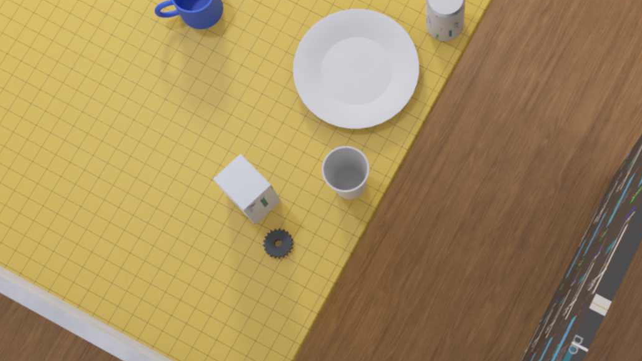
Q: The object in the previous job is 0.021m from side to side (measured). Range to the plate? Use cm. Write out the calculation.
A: Actual size ≈ 21.5 cm
Edges: (293, 68), (418, 68)
Apparent size = 418 − 293 = 125 px
Focal length ≈ 1120 px
Depth = focal length × actual size / apparent size = 1120 × 21.5 / 125 = 192.6 cm
